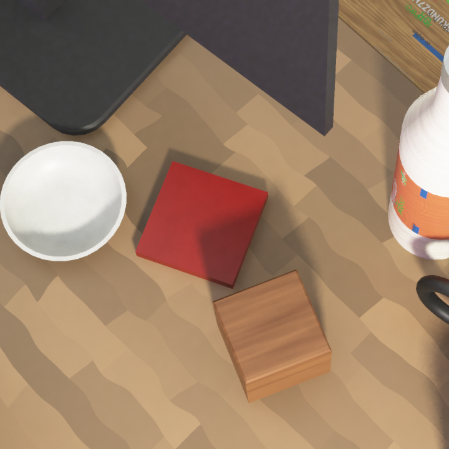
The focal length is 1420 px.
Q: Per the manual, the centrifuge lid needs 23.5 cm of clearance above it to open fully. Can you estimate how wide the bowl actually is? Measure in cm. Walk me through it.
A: Depth: about 93.9 cm
Endpoints: (18, 245), (107, 156)
Apparent size = sqrt((107 - 18)^2 + (245 - 156)^2) = 126 px
Real size = depth * apparent size / focal length = 93.9 * 126 / 1420 = 8.3 cm
